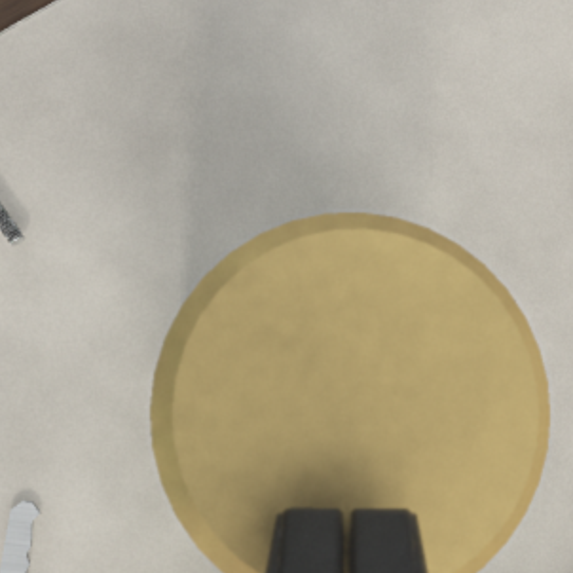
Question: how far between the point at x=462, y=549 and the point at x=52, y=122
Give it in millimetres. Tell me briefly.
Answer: Looks like 183 mm.

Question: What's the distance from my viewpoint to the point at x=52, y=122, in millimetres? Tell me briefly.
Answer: Maybe 254 mm.

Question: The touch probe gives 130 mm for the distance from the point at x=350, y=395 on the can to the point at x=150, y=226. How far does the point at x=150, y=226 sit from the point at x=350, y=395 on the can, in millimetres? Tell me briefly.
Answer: Straight line: 130 mm.

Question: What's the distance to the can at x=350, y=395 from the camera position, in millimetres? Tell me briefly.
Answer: The camera is 138 mm from the can at x=350, y=395.

